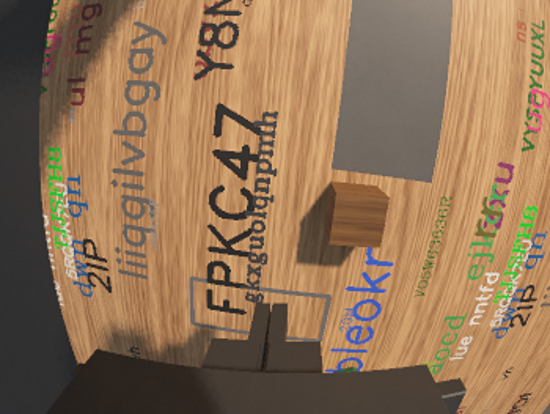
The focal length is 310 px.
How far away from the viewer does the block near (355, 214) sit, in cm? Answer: About 15.9 cm
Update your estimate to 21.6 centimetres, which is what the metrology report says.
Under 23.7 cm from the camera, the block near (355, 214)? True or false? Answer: True
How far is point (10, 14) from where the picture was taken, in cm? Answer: About 107.4 cm
